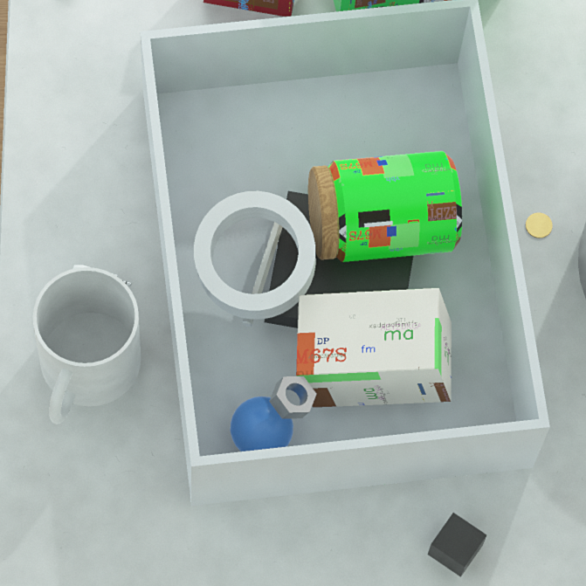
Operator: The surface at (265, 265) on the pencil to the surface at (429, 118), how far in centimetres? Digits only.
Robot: 22
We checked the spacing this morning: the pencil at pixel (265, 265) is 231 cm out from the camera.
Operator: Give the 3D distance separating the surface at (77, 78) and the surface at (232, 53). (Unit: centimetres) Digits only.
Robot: 16
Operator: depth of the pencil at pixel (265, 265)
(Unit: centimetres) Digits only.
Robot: 231
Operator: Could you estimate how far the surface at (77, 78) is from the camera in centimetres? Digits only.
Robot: 241
